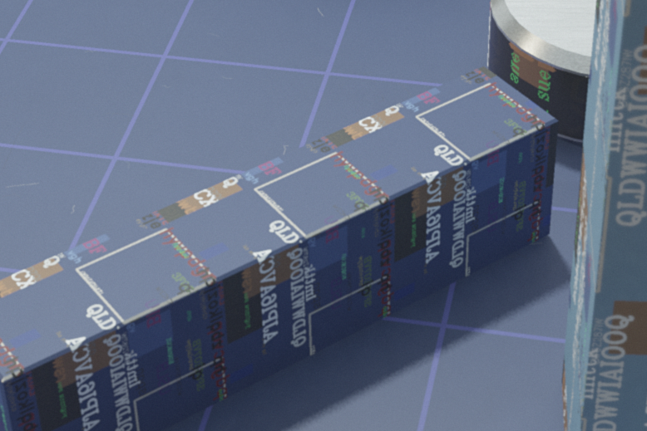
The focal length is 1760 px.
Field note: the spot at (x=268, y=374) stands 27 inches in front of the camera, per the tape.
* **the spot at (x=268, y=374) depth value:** 27 inches
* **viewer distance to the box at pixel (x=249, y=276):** 26 inches
